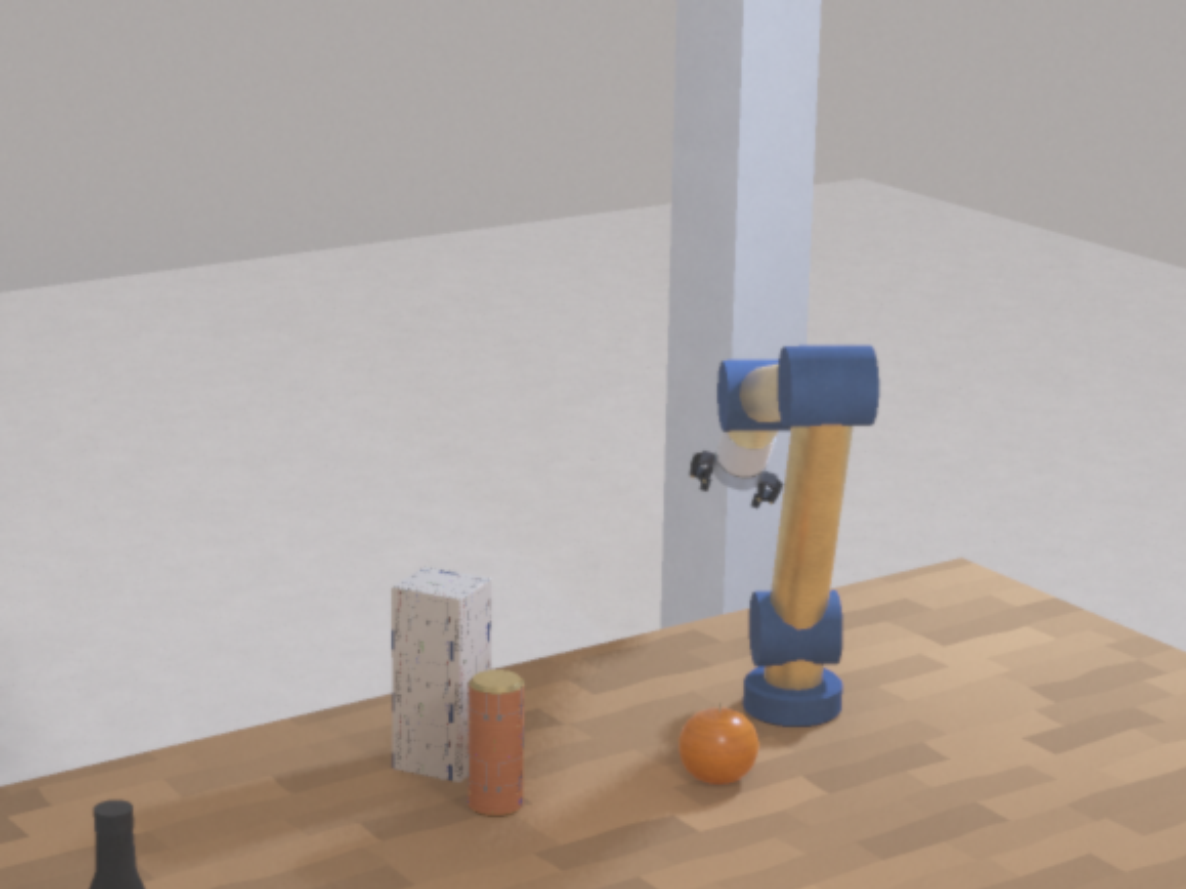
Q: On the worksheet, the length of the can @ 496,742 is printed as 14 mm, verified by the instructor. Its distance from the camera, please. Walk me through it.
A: 14 mm can't be right, so I'll go by the picture.
Physical size ≈ 14.0 cm
Endpoints: (495, 816), (497, 671)
Apparent size = √((497 − 495)² + (816 − 671)²) = 145 px
Focal length ≈ 2810 px
Distance from the camera = focal length × physical size ÷ apparent size = 2810 × 14.0 ÷ 145 = 271.3 cm
